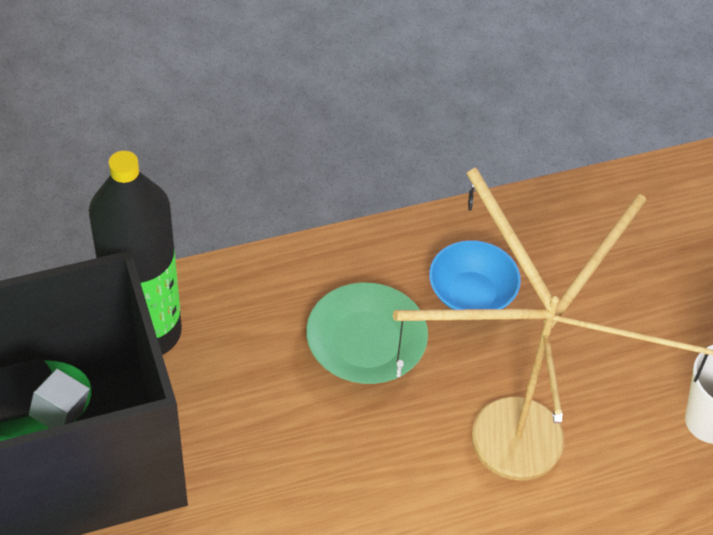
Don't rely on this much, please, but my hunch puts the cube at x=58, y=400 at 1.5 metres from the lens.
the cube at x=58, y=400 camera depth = 1.45 metres.
